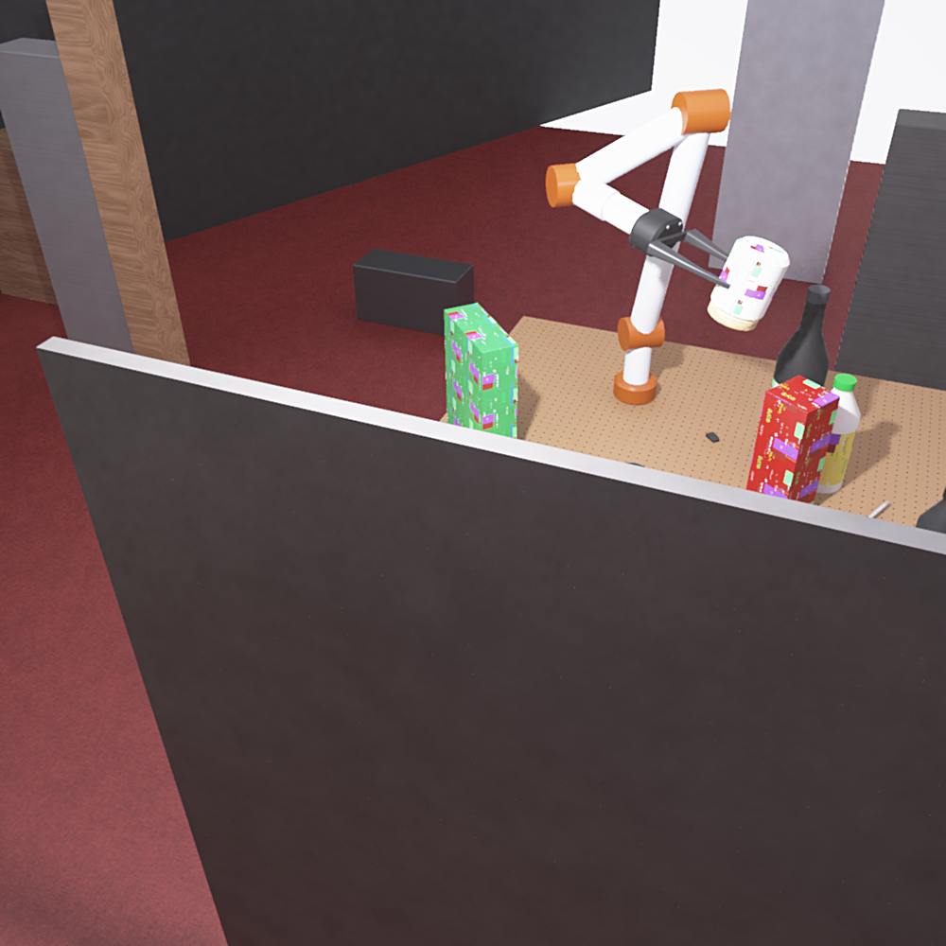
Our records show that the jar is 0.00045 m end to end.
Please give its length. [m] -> 0.00045 m can't be right. It looks like about 0.12 m.
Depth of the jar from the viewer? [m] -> around 1.22 m
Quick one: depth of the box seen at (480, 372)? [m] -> around 1.43 m
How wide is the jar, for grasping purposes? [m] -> around 0.07 m
